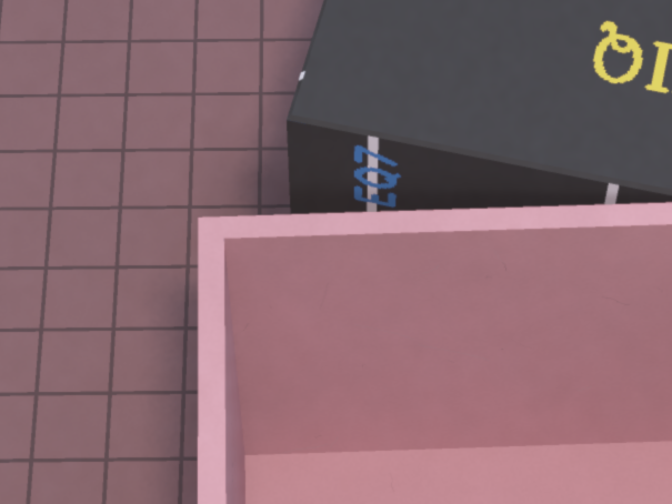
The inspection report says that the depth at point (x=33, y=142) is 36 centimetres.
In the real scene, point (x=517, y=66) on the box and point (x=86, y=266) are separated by 9.3 centimetres, point to point.
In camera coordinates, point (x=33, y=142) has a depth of 36 centimetres.
